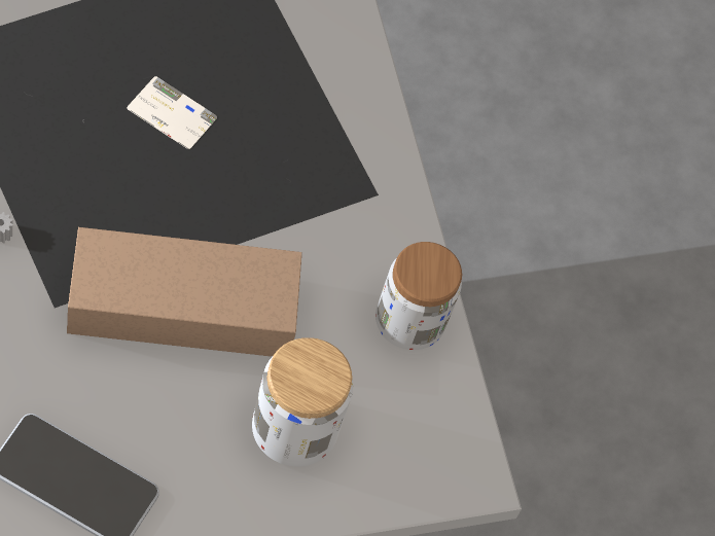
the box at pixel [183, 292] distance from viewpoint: 2.07 m
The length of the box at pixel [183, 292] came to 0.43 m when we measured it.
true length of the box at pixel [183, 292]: 0.43 m
